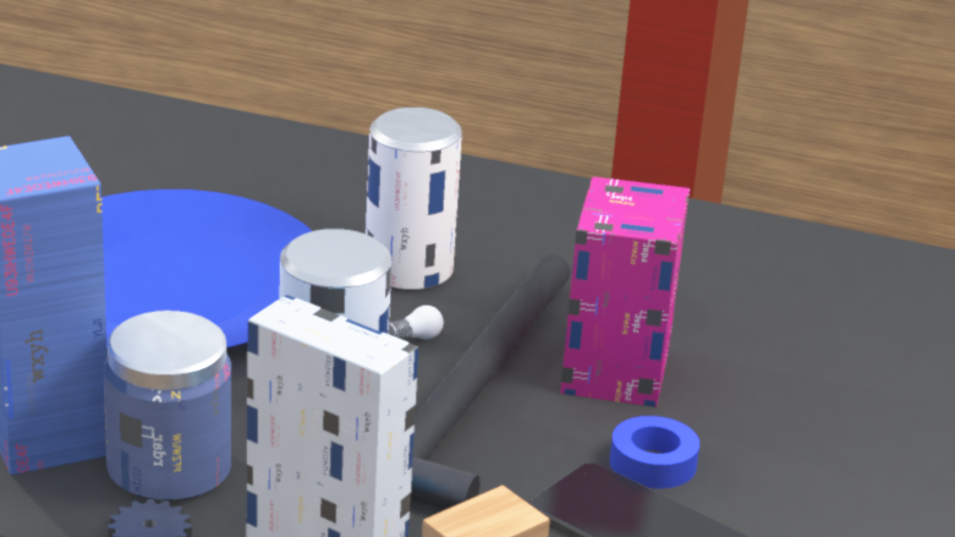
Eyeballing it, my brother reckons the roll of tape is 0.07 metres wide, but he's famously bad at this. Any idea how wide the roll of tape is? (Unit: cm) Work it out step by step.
Depth ≈ 146.8 cm
Endpoints: (612, 446), (697, 458)
Size in the image = √((697 - 612)² + (458 - 446)²) = 86 px
Focal length ≈ 2270 px
Actual size = depth × size in the image / focal length = 146.8 × 86 / 2270 = 5.6 cm
